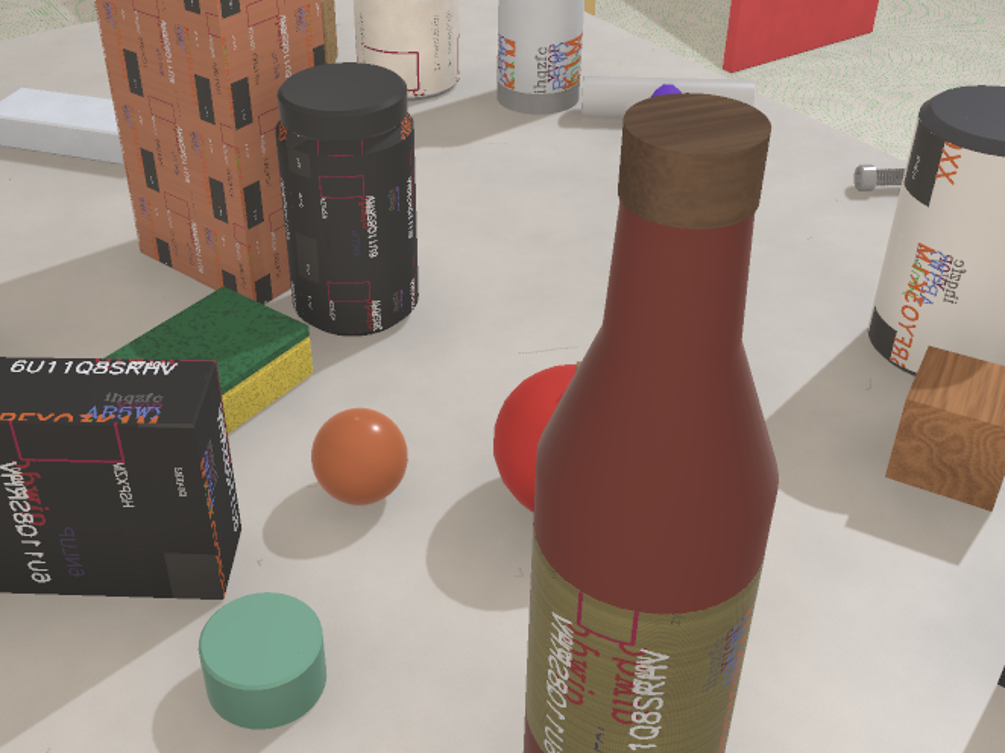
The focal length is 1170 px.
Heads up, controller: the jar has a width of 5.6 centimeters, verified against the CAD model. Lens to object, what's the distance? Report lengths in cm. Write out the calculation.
True span ≈ 5.6 cm (as stated)
Opposite edges: (283, 201), (415, 197)
Span in the image = √((415 - 283)² + (201 - 197)²) = 132 px
Depth = focal length × true span / span in the image = 1170 × 5.6 / 132 = 49.6 cm
